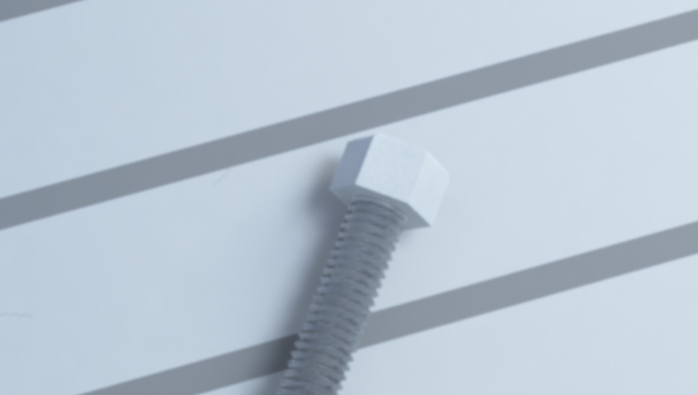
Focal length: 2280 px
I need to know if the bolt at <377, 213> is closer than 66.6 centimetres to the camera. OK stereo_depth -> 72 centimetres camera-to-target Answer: no
